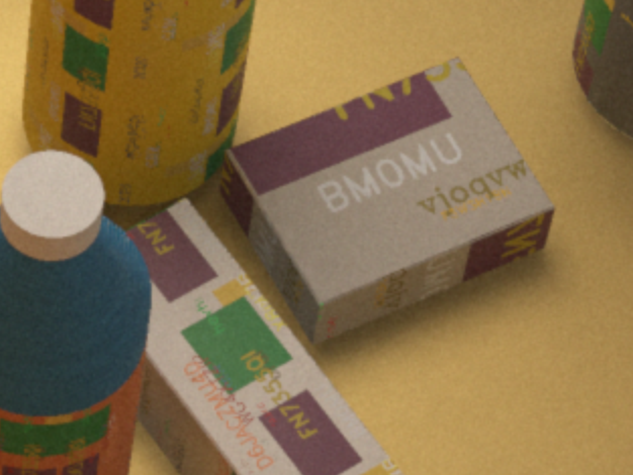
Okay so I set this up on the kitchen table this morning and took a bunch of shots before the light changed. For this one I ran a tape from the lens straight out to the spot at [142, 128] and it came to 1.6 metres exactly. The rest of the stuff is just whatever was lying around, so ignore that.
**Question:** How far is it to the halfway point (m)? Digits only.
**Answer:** 0.8

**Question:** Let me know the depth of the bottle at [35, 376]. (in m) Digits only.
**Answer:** 1.46

